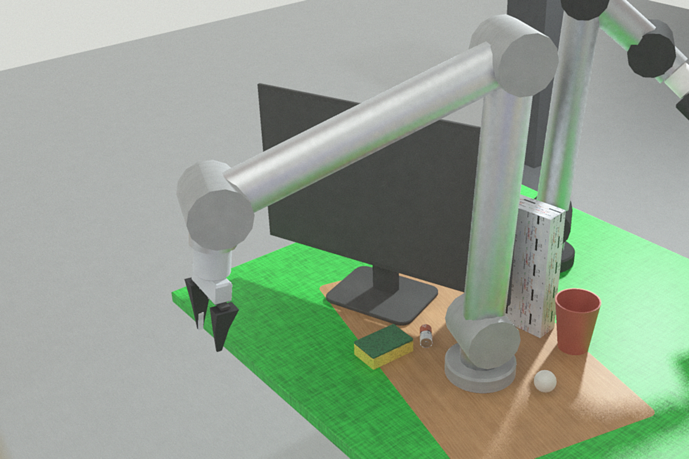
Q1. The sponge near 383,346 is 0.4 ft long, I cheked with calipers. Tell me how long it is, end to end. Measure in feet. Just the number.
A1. 0.4

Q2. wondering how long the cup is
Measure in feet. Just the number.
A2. 0.5

